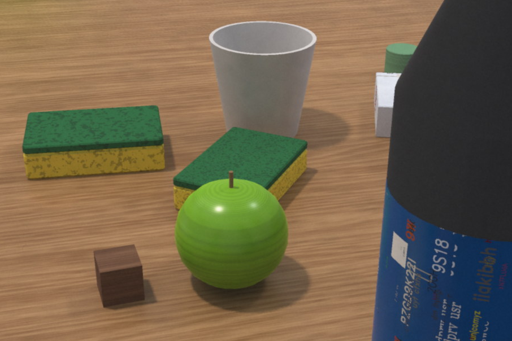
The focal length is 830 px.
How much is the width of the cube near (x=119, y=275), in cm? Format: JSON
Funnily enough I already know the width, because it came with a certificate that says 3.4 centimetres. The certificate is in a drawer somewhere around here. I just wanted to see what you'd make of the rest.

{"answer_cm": 3.4}

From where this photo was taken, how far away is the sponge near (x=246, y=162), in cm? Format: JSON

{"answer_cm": 77.3}

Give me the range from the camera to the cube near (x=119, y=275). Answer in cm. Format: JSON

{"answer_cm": 61.9}

